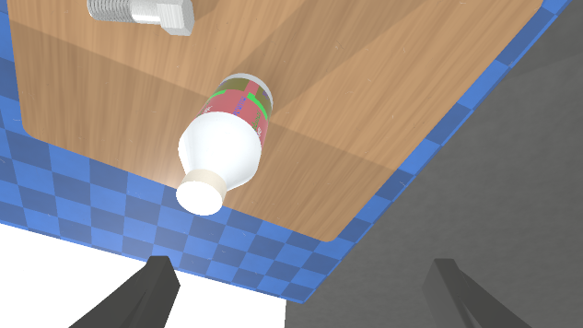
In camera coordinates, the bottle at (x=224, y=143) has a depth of 197 millimeters.
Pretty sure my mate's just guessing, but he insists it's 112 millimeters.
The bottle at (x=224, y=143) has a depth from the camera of 197 millimeters.
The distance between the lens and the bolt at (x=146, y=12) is 241 millimeters.
